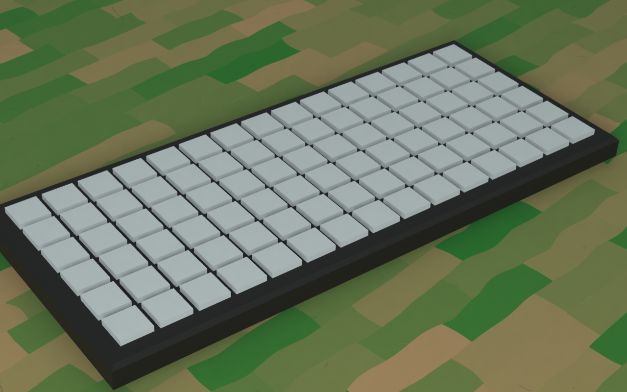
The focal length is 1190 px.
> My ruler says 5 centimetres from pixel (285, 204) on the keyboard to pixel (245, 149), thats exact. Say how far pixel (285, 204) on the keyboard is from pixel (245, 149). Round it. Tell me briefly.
5 centimetres
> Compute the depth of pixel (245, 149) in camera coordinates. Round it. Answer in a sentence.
The camera is 59 centimetres from pixel (245, 149).
